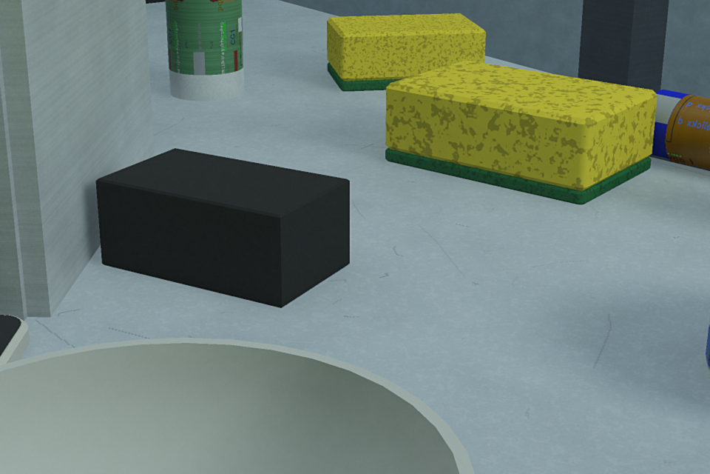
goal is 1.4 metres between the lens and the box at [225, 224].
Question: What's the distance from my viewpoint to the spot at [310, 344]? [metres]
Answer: 0.387 metres

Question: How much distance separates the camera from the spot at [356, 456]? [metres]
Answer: 0.277 metres

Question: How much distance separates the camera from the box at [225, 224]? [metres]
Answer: 0.414 metres

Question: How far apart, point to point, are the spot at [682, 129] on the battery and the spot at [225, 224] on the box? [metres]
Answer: 0.245 metres

